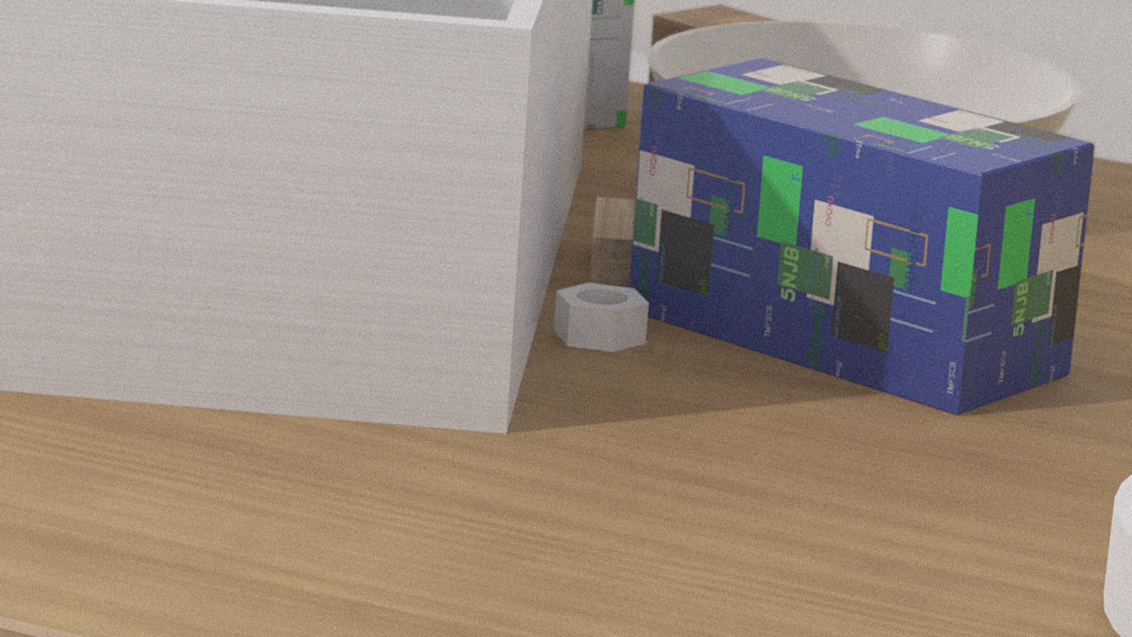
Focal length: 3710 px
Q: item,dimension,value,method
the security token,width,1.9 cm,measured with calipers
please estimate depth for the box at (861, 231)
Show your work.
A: Real size ≈ 9.5 cm
Edge pixels: (820, 371), (892, 91)
Apparent size = √((892 − 820)² + (371 − 91)²) = 289 px
Distance = focal length × real size / apparent size = 3710 × 9.5 / 289 = 122.0 cm
